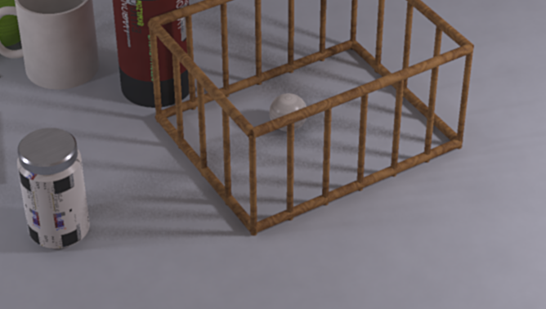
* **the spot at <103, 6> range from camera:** 1.79 metres.
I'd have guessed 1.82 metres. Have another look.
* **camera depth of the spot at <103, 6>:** 1.79 metres.
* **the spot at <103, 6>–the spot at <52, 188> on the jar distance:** 0.46 metres.
